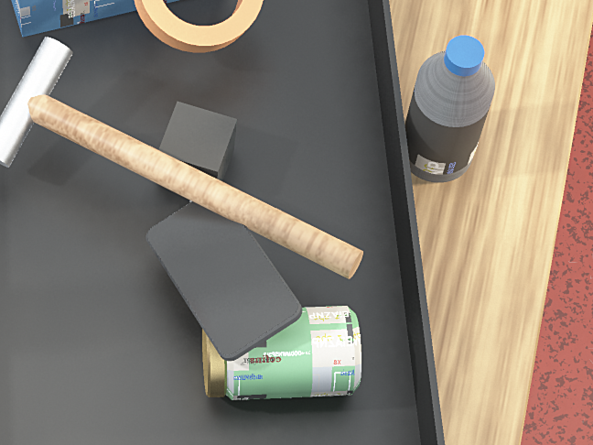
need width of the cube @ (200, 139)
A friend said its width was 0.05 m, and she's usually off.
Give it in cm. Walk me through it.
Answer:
Depth: about 166.1 cm
Edges: (168, 127), (233, 151)
Size in the image = sqrt((233 - 168)^2 + (151 - 127)^2) = 69 px
Focal length: about 2000 px
Real size = depth * size in the image / focal length = 166.1 * 69 / 2000 = 5.7 cm
